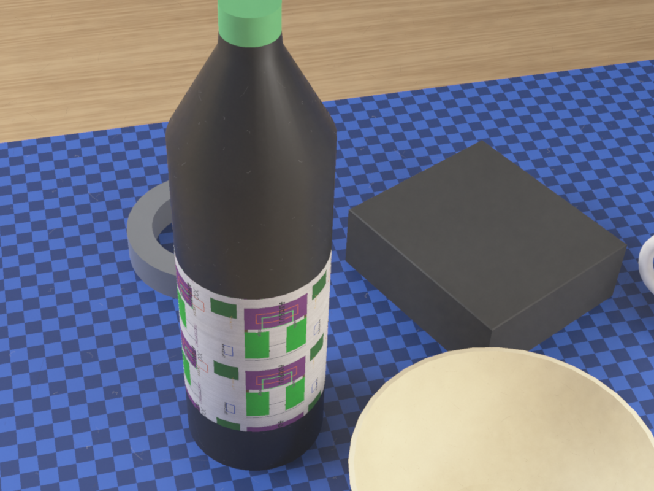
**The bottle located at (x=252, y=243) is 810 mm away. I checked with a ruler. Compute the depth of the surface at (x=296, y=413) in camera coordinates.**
It's 961 mm away.

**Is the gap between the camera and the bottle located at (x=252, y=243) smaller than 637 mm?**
No

